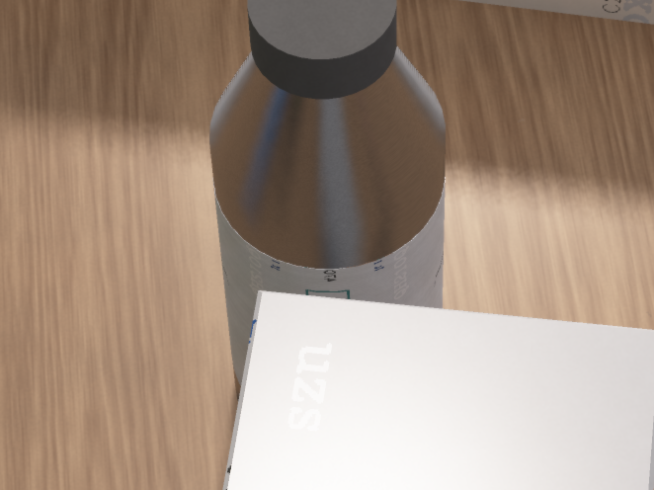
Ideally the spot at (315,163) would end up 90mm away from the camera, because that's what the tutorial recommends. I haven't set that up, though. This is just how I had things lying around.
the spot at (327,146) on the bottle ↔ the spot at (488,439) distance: 158mm.
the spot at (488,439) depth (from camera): 382mm.
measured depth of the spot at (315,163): 532mm.
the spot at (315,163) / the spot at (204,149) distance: 151mm.
